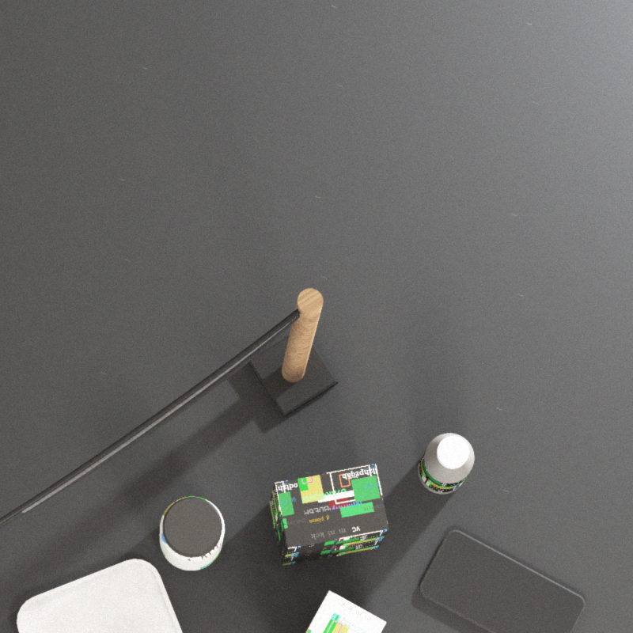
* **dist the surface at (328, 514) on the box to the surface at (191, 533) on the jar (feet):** 0.5
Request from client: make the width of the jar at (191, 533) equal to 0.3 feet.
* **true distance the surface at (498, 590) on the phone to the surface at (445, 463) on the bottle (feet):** 0.6
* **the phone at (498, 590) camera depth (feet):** 12.3
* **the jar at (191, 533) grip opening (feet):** 0.2
